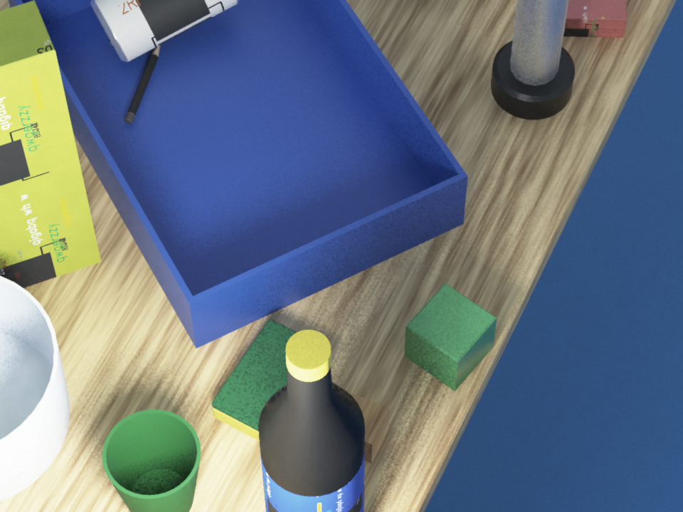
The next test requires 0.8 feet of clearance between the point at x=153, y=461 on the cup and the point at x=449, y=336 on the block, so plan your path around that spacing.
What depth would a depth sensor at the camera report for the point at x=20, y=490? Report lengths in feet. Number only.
5
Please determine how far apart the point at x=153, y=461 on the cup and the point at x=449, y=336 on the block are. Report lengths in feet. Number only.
0.9
